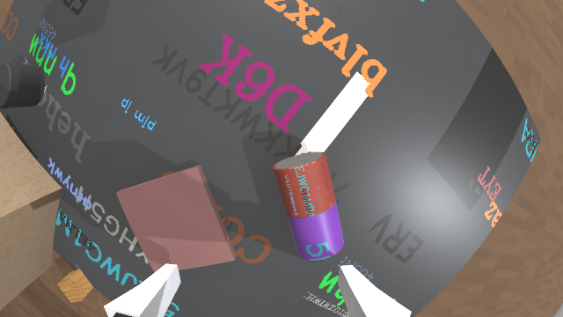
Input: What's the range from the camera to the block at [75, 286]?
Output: The camera is separated from the block at [75, 286] by 13 centimetres.
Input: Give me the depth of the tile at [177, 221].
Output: Seen from the camera, the tile at [177, 221] lies at a depth of 13 centimetres.
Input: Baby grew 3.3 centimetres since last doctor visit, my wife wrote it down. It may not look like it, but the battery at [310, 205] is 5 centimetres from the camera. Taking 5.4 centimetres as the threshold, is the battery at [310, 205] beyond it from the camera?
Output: Nope
